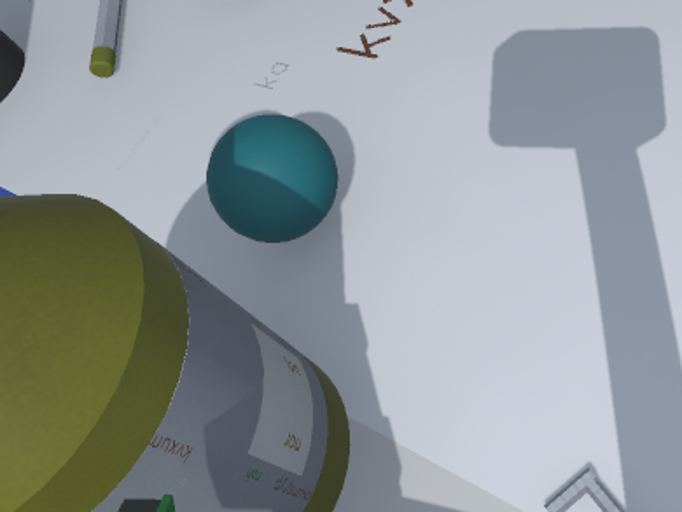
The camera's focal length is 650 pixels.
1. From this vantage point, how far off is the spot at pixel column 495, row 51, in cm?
Around 22.1 cm
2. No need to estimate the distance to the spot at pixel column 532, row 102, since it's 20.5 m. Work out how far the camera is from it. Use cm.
Roughly 20.5 cm. The 20.5 m figure must have the wrong number or unit.
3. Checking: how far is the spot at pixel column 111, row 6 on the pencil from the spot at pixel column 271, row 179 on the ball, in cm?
Around 18.3 cm
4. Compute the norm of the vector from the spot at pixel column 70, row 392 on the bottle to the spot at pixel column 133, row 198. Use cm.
Around 16.6 cm
